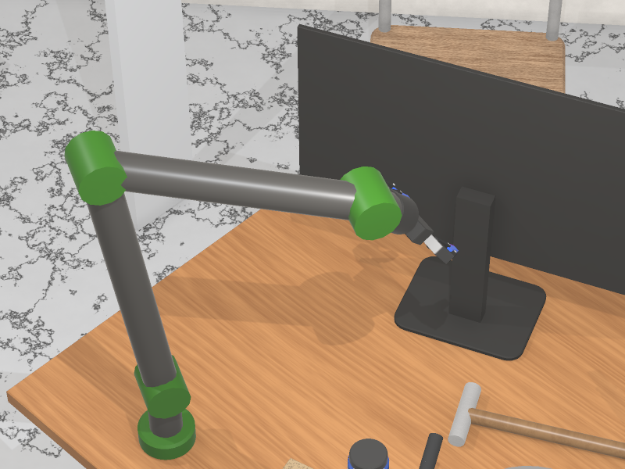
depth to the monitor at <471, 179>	299 cm
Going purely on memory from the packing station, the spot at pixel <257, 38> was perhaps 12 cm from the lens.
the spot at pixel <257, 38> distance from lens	512 cm
